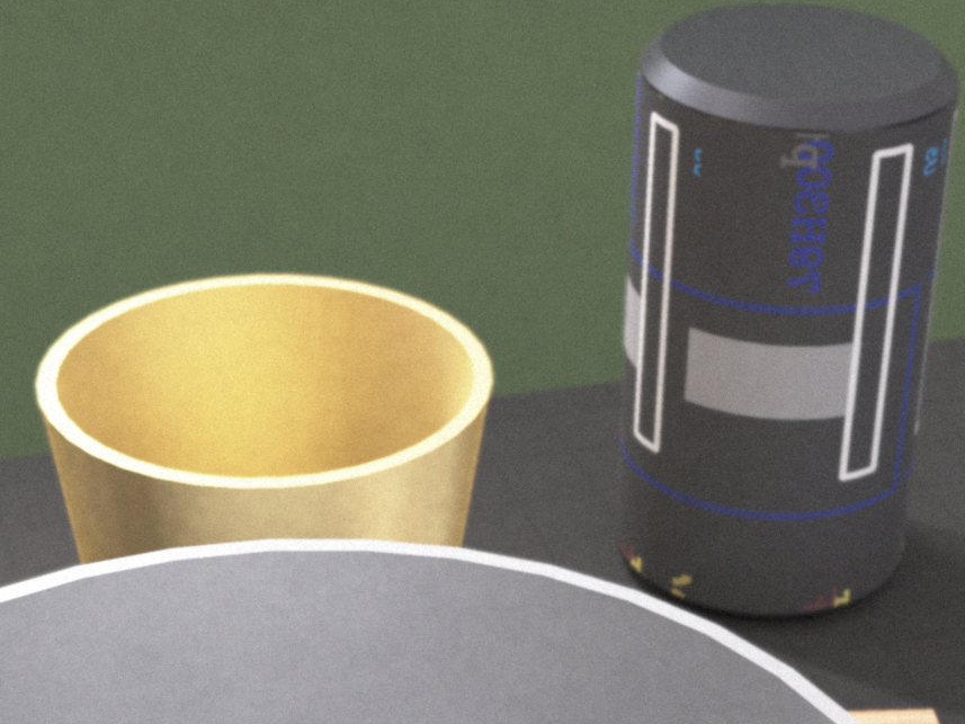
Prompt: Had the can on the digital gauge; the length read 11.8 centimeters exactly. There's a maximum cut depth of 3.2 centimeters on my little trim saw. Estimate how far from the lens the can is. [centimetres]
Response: 43.1 centimeters

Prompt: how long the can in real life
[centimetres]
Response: 11.8 centimeters

